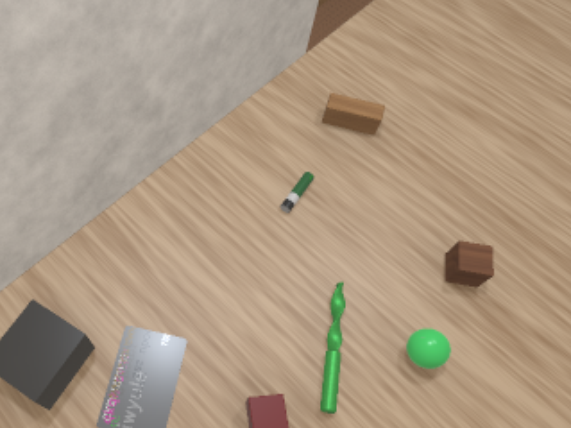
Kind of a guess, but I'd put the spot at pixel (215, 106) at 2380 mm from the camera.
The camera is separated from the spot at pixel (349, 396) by 419 mm.
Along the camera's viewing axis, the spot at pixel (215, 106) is 1113 mm out.
